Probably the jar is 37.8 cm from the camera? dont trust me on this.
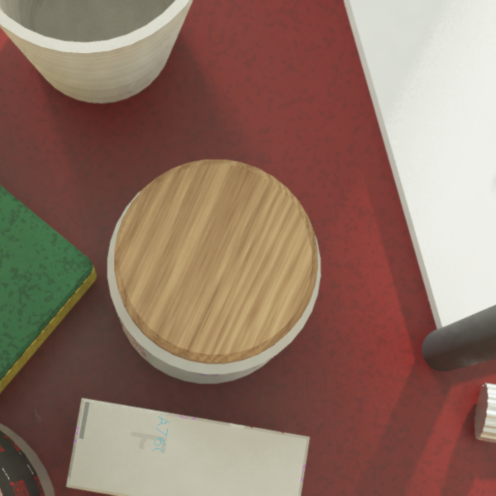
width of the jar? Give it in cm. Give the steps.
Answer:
Depth ≈ 43.0 cm
Edge pixels: (114, 306), (313, 233)
Size in the image = sqrt((313 - 114)^2 + (306 - 233)^2) = 212 px
Focal length ≈ 1480 px
Real size = depth * size in the image / focal length = 43.0 * 212 / 1480 = 6.2 cm
